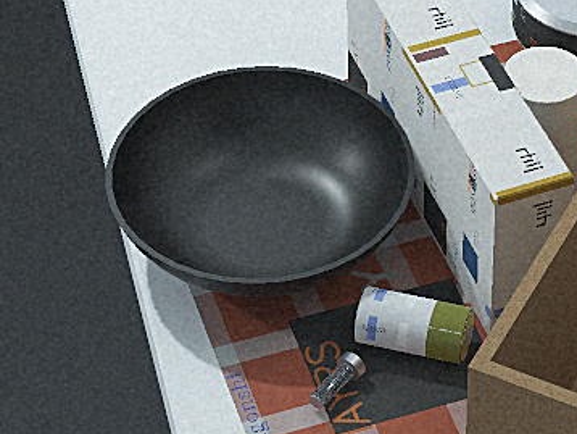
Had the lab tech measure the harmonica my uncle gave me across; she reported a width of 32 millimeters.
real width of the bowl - 143 millimeters
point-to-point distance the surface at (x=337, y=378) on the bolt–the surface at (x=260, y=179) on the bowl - 137 millimeters
